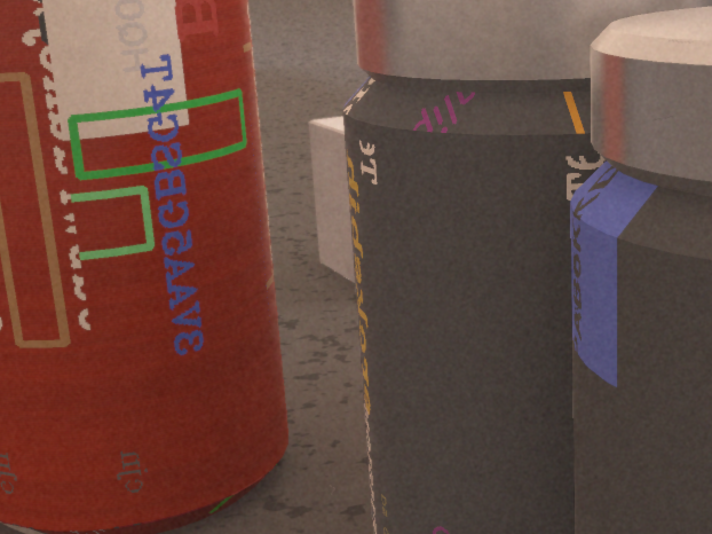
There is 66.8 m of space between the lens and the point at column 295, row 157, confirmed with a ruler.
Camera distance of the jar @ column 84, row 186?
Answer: 22.5 centimetres
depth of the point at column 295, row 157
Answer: Roughly 66.8 centimetres. The 66.8 m figure must have the wrong number or unit.
